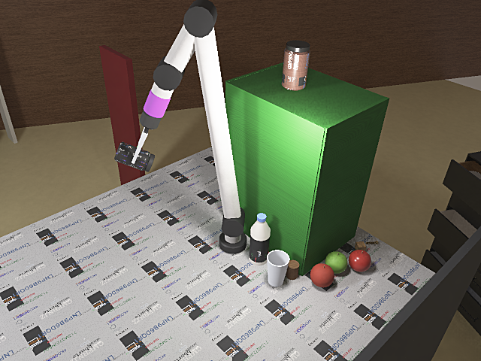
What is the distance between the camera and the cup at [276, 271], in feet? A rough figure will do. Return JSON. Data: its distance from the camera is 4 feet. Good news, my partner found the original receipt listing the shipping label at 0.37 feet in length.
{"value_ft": 4}
